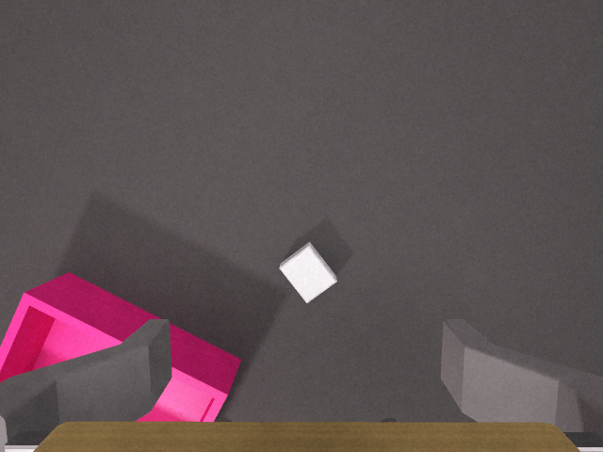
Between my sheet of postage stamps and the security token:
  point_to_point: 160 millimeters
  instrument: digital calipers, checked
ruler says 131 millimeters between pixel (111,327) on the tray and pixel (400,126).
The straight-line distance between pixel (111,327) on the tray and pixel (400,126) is 131 millimeters.
